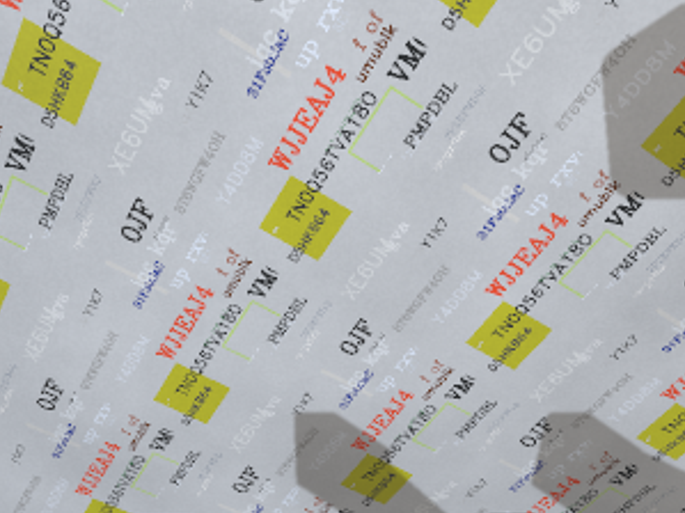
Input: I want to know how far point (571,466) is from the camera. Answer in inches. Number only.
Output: 7.4
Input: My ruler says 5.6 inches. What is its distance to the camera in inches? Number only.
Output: 5.6
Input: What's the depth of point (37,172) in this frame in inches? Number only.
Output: 4.5
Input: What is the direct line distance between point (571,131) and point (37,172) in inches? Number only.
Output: 3.3
